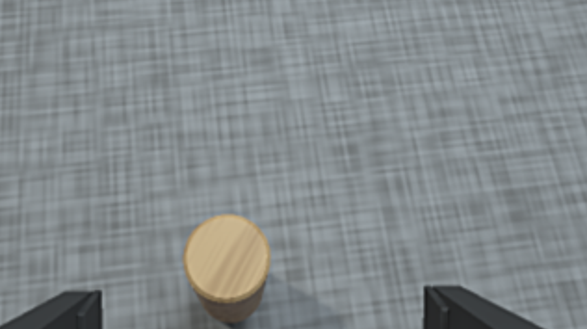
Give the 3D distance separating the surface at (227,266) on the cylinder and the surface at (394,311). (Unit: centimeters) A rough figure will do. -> approx. 11 cm
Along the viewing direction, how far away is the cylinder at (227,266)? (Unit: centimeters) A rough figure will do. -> approx. 21 cm
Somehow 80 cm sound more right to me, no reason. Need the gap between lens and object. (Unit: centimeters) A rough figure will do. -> approx. 21 cm
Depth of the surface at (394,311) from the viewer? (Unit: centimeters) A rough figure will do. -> approx. 29 cm
